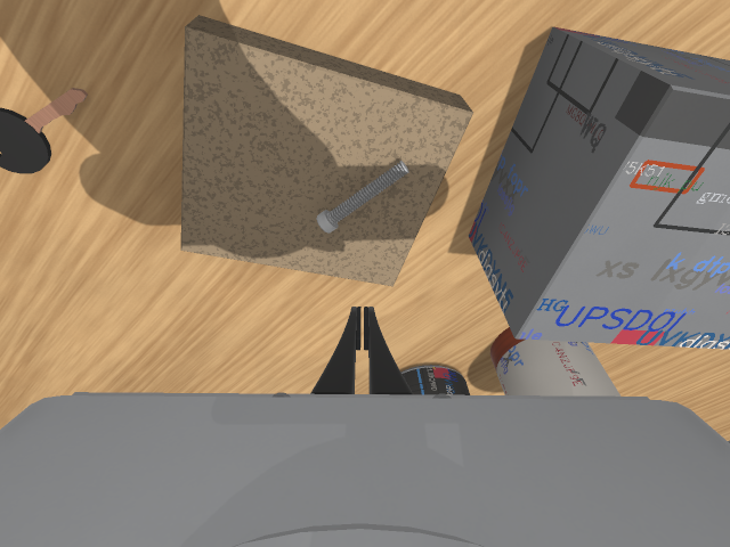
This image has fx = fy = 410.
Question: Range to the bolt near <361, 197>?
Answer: Looks like 171 mm.

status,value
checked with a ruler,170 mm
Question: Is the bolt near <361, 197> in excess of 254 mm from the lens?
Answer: nope

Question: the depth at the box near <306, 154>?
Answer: Depth: 163 mm.

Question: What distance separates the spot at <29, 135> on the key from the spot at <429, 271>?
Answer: 196 mm

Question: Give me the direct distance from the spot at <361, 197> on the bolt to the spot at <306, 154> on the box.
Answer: 28 mm

